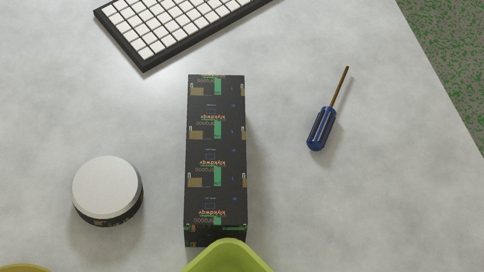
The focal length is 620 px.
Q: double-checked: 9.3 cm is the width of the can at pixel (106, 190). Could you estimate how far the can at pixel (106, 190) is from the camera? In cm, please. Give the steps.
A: Actual size = 9.3 cm (given)
Edges: (72, 202), (141, 179)
Size in the image = √((141 - 72)² + (202 - 179)²) = 73 px
Distance from the camera = focal length × actual size / size in the image = 620 × 9.3 / 73 = 79.0 cm
